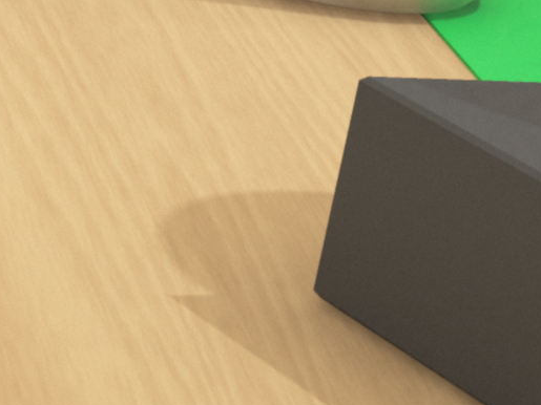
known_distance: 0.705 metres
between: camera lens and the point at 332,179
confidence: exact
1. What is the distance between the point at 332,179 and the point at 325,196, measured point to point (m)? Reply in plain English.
Straight-line distance, the point at 332,179 to the point at 325,196: 0.013 metres.
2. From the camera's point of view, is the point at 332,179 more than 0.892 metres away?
no
